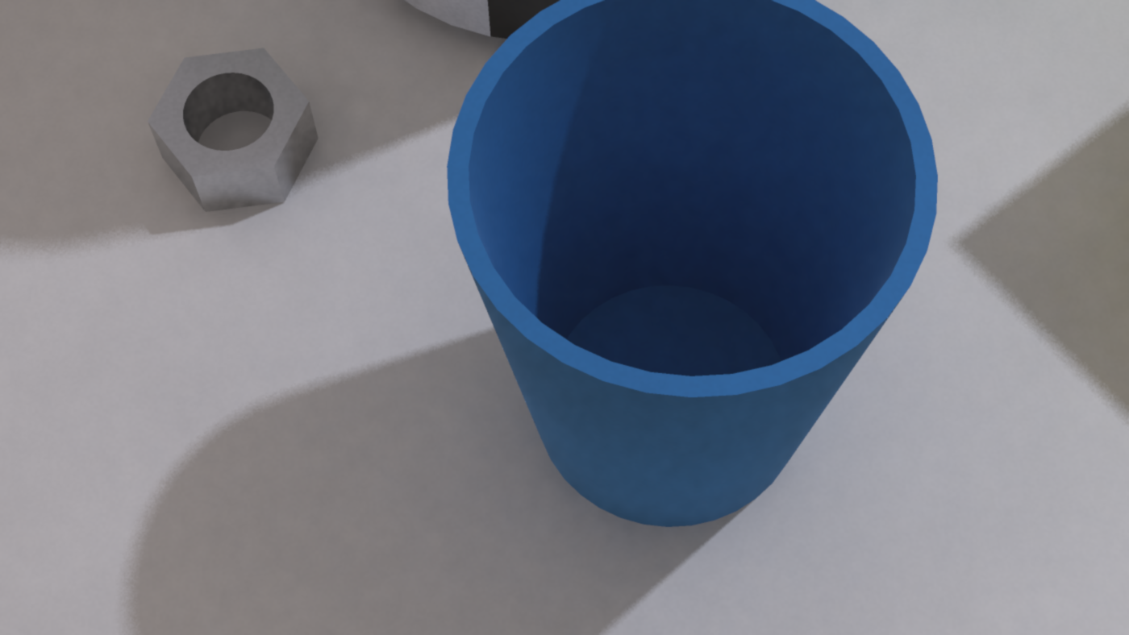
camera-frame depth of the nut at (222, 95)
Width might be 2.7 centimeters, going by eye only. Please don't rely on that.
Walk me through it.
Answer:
Real span ≈ 2.9 cm
Edges: (155, 139), (313, 119)
Span in pixels = √((313 - 155)² + (139 - 119)²) = 159 px
Focal length ≈ 1890 px
Distance = focal length · real span / span in pixels = 1890 · 2.9 / 159 = 34.5 cm
